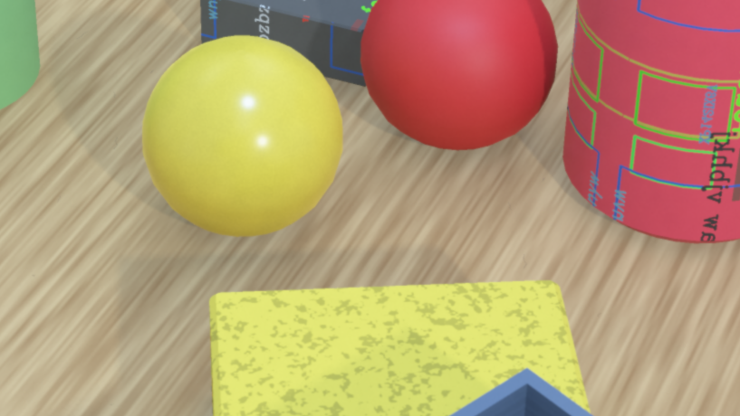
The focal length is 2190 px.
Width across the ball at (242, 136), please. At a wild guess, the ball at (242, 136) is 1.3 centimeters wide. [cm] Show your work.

Depth ≈ 71.4 cm
Opposite edges: (142, 136), (342, 136)
Apparent span = 342 − 142 = 200 px
True span = depth × apparent span / focal length = 71.4 × 200 / 2190 = 6.5 cm
